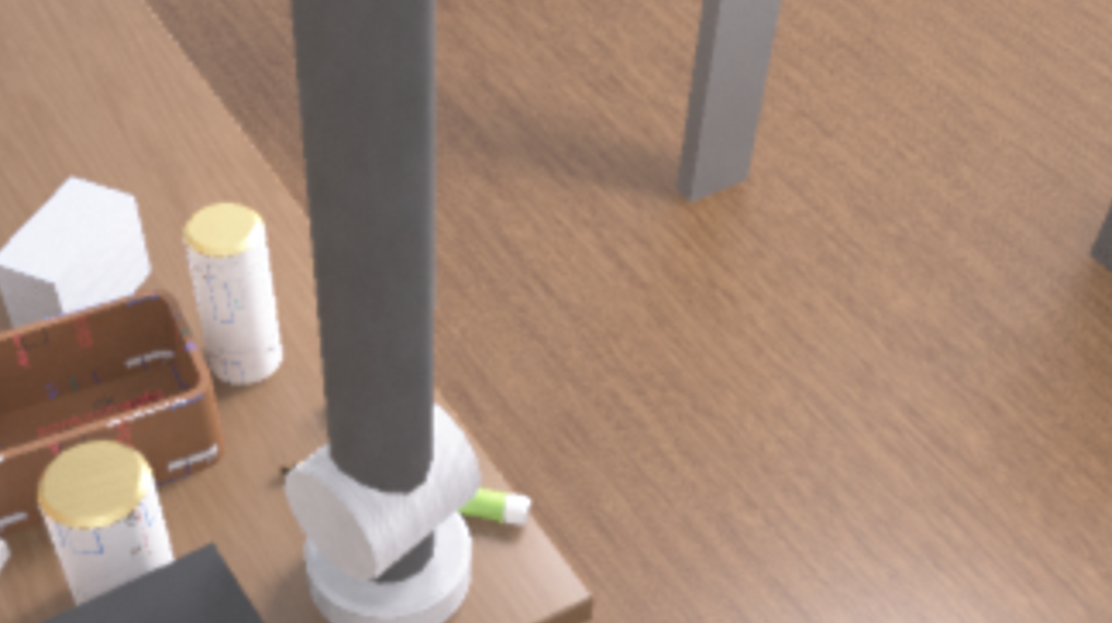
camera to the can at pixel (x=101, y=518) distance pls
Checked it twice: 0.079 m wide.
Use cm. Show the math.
Real span ≈ 7.9 cm (from the question)
Opposite edges: (54, 533), (154, 496)
Apparent span = sqrt((154 - 54)^2 + (533 - 496)^2) = 107 px
Focal length ≈ 1450 px
Distance = focal length * real span / apparent span = 1450 * 7.9 / 107 = 107.1 cm
